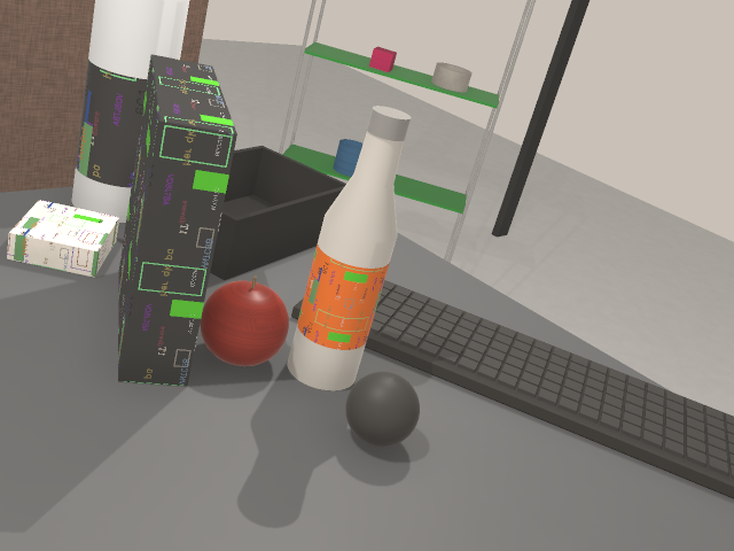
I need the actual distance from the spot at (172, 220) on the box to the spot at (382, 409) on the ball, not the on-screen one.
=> 7.9 in
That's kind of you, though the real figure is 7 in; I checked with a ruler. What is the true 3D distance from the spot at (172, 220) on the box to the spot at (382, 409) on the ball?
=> 7 in
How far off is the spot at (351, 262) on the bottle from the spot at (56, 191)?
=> 14.9 in
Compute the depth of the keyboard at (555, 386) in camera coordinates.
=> 26.8 in
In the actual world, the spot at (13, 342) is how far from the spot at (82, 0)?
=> 22 in
